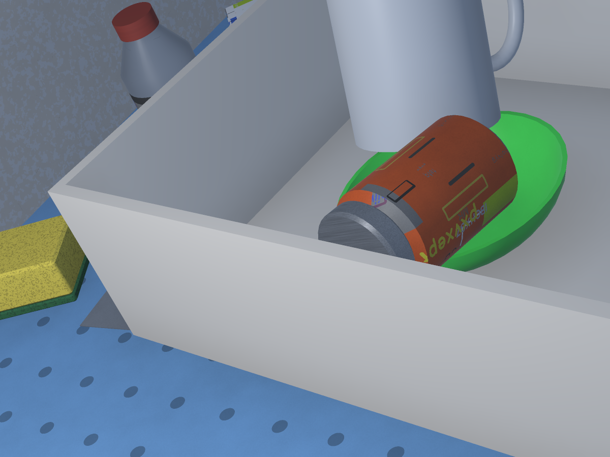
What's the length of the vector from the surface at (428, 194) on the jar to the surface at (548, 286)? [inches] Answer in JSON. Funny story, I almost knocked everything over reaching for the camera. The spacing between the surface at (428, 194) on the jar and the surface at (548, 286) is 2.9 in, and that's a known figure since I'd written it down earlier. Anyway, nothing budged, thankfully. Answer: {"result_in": 2.9}
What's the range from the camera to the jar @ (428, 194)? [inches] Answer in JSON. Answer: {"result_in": 22.2}
